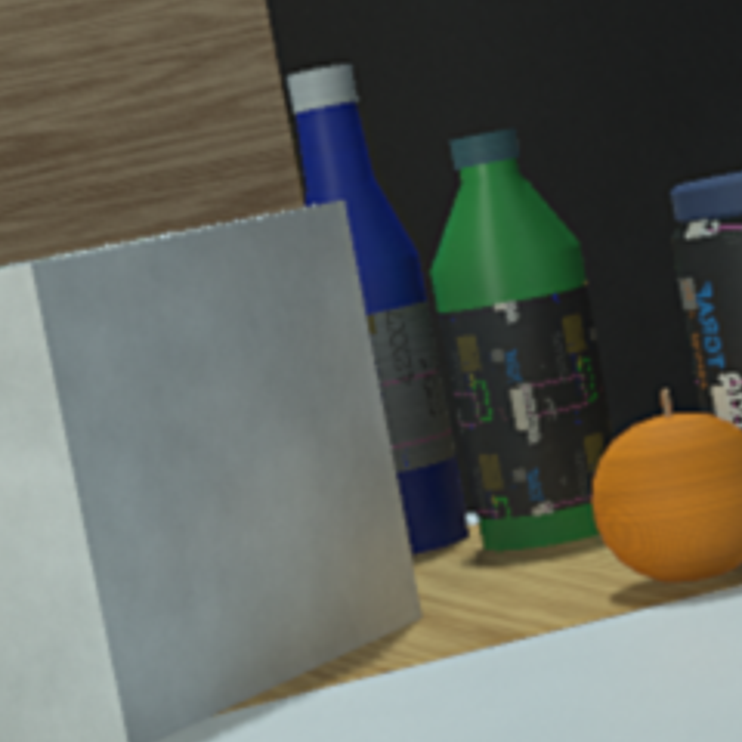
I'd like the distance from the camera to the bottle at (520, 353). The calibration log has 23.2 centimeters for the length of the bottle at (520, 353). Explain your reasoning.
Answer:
Actual size = 23.2 cm (from the question)
Opposite edges: (482, 137), (557, 541)
Apparent size = √((557 − 482)² + (541 − 137)²) = 411 px
Focal length ≈ 2670 px
Depth = focal length × actual size / apparent size = 2670 × 23.2 / 411 = 150.7 cm
